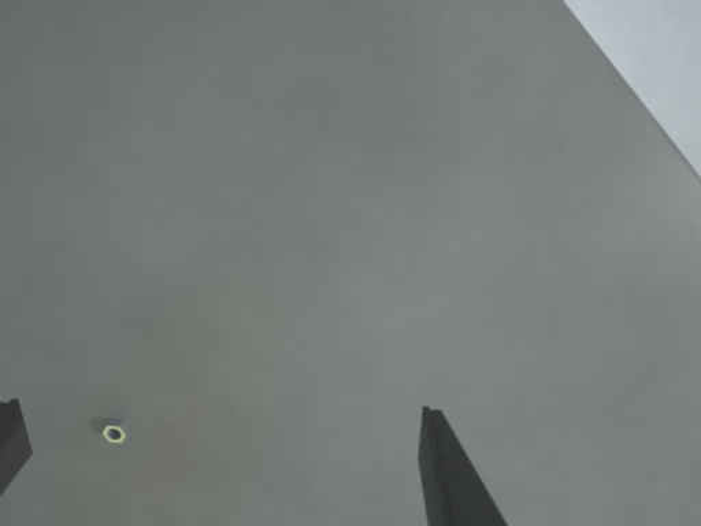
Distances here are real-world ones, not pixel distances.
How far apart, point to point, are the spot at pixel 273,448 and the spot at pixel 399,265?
11.1 centimetres
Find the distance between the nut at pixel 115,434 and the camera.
25.3 centimetres
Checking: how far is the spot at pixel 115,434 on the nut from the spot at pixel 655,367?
24.2 centimetres
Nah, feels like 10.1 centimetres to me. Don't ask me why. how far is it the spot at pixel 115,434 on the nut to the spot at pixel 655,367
24.2 centimetres
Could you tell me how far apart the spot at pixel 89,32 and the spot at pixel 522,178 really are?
15.9 centimetres
